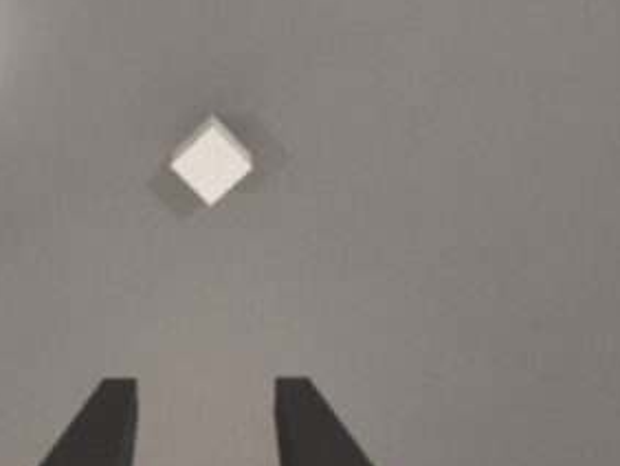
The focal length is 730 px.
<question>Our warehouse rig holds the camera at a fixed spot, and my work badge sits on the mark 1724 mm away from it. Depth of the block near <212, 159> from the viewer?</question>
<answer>The depth is 413 mm.</answer>
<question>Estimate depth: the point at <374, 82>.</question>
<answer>443 mm.</answer>
